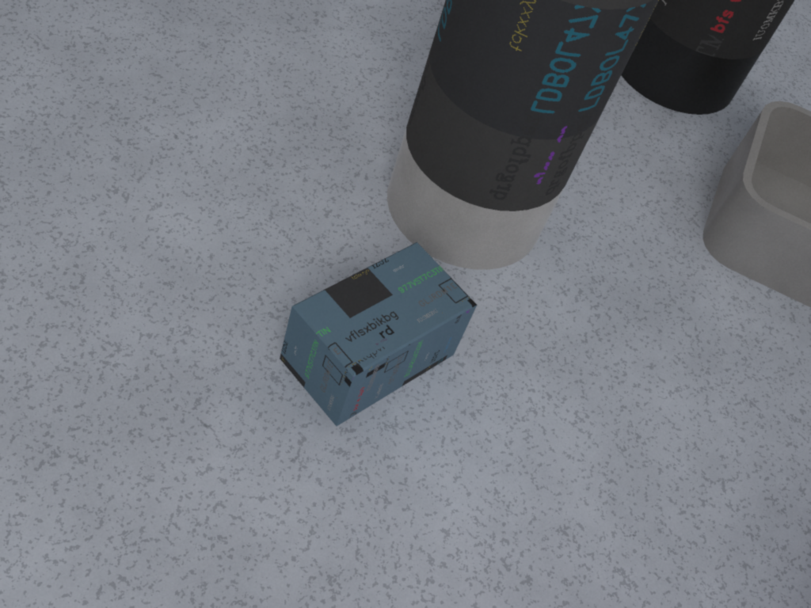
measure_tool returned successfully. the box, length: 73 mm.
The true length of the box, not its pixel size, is 73 mm.
